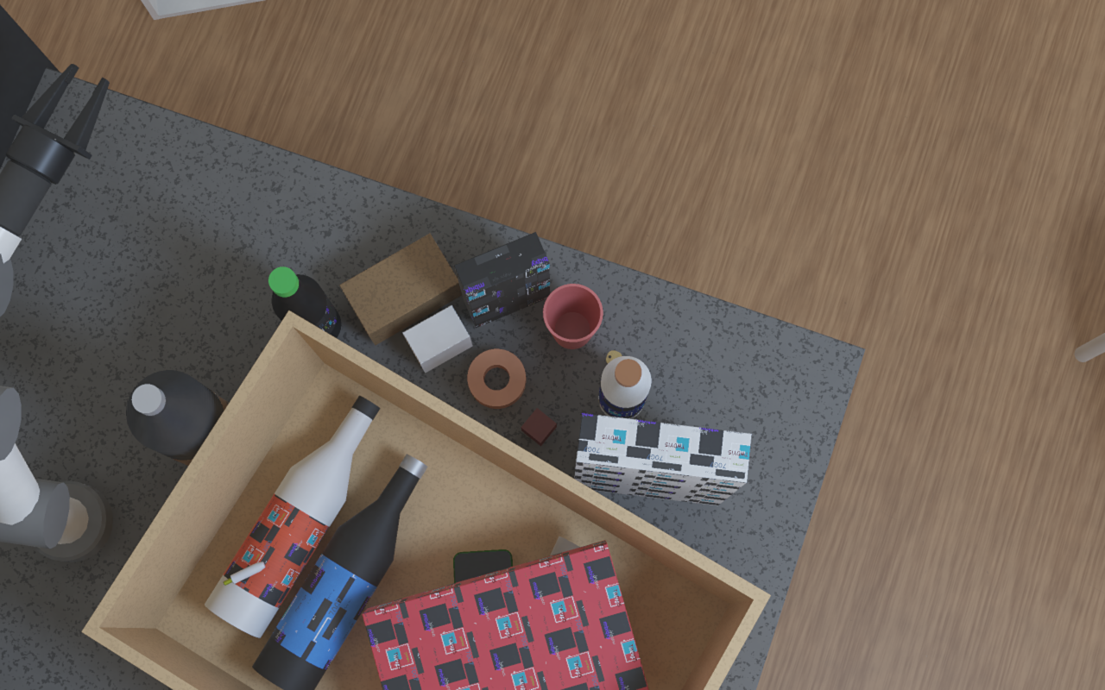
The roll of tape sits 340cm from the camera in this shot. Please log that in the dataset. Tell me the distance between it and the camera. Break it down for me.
Depth = 340.0 cm (your figure)
No estimate is needed, so the answer is 340.0 cm.
